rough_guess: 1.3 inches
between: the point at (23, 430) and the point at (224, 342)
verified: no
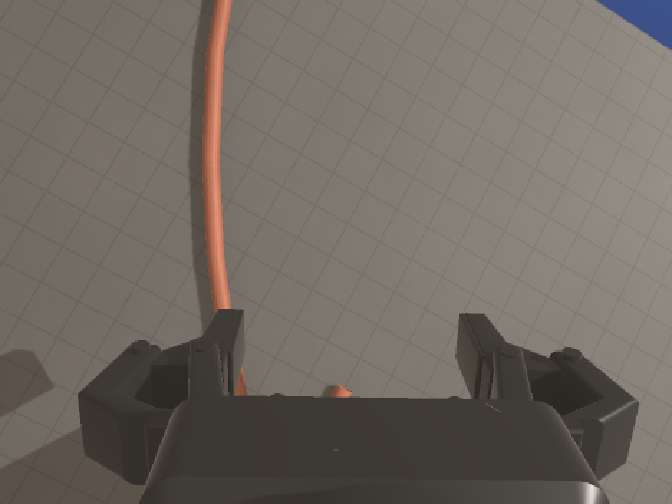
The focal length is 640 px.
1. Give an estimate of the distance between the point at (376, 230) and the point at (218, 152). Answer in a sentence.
The direct distance between the point at (376, 230) and the point at (218, 152) works out to 2.6 inches.
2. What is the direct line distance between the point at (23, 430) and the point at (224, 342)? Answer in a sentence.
The vector from the point at (23, 430) to the point at (224, 342) has a length of 4.3 inches.
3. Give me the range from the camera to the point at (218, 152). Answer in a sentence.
The range from the camera to the point at (218, 152) is 9.2 inches.
